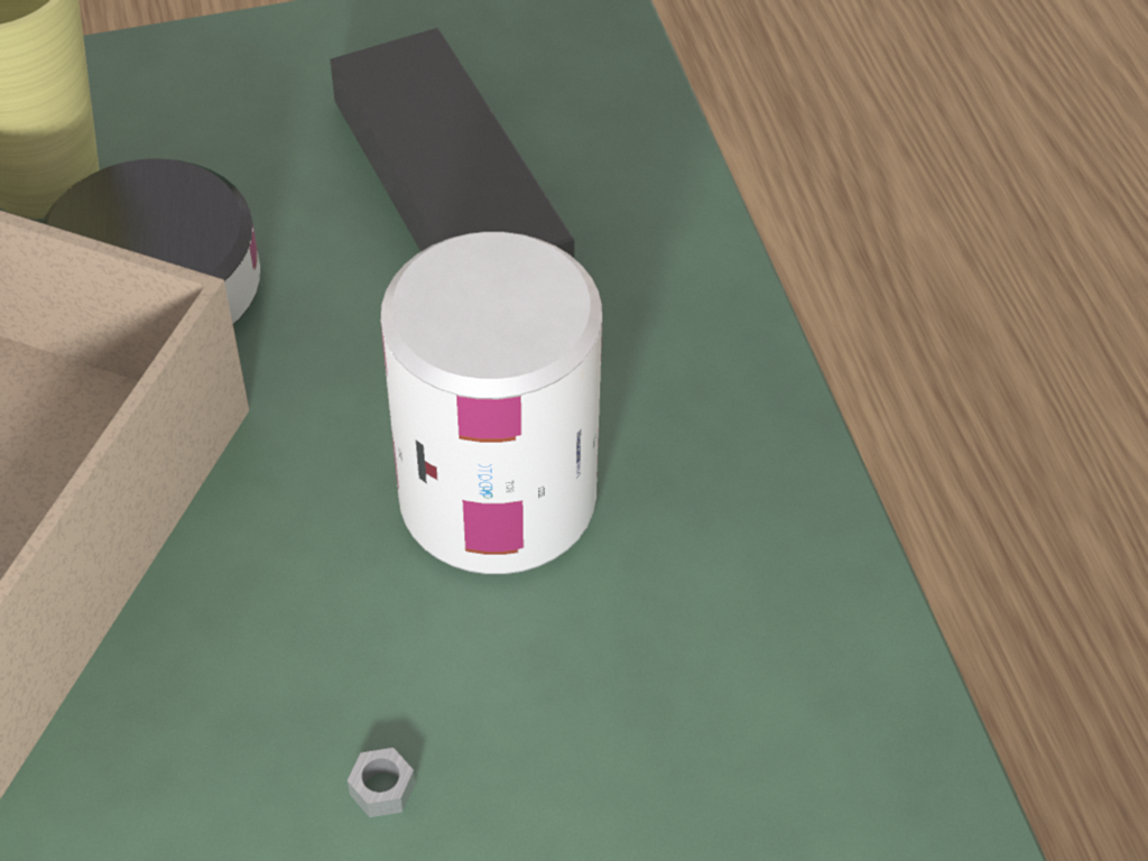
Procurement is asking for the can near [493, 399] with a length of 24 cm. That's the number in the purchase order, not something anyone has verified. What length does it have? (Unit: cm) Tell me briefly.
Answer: Along its longest axis, the can near [493, 399] measures 12.5 cm.
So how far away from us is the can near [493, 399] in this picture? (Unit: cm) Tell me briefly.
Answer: The depth of the can near [493, 399] is 62.7 cm.
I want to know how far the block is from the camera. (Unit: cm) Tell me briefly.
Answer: The camera sees the block at a depth of 81.2 cm.
